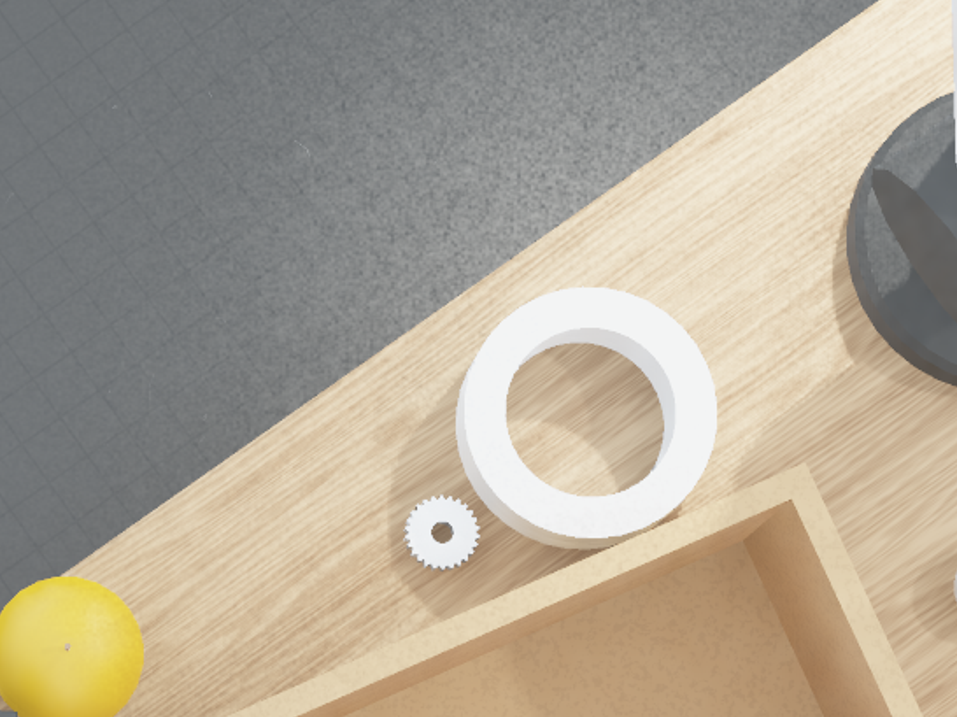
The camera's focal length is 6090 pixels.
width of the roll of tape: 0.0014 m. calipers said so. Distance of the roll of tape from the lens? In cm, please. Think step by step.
0.0014 m can't be right, so I'll go by the picture.
Actual span: about 11.8 cm
Opposite edges: (491, 511), (677, 325)
Span in pixels = sqrt((677 - 491)^2 + (511 - 325)^2) = 263 px
Distance from the camera = focal length * actual span / span in pixels = 6090 * 11.8 / 263 = 273.2 cm
